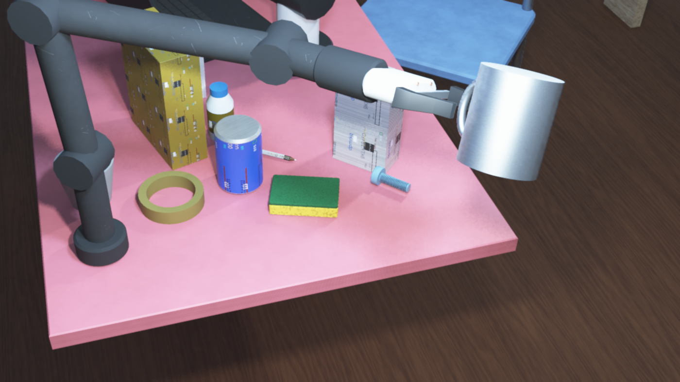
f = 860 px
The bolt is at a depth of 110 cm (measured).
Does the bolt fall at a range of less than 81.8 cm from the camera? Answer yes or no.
No.
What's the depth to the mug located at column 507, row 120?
About 69.5 cm.
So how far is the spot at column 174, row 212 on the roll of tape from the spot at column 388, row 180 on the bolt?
About 27.3 cm.
